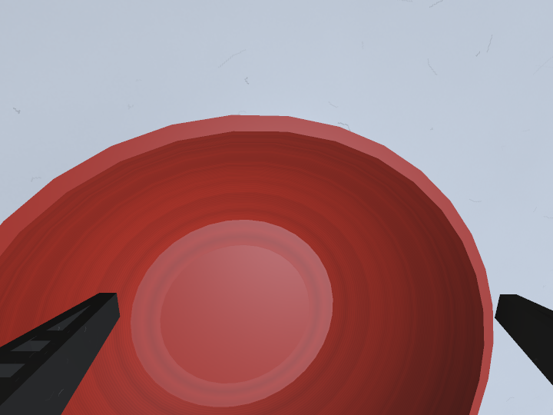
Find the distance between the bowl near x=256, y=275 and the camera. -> 11.5 cm.
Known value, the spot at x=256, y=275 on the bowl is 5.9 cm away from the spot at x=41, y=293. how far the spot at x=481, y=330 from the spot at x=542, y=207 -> 8.4 cm.
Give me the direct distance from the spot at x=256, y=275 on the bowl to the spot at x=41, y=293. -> 5.9 cm.
